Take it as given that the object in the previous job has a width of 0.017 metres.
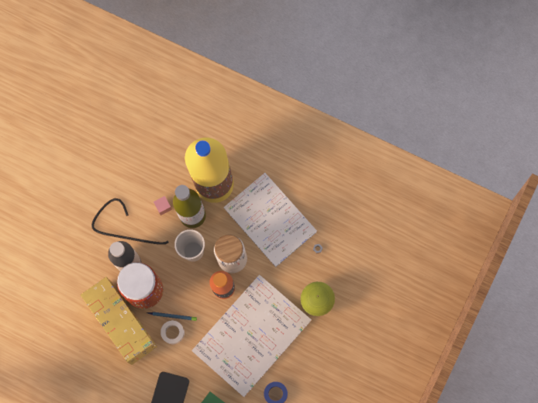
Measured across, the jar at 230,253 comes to 0.06 metres.
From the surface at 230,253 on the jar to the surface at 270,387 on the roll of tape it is 0.31 metres.
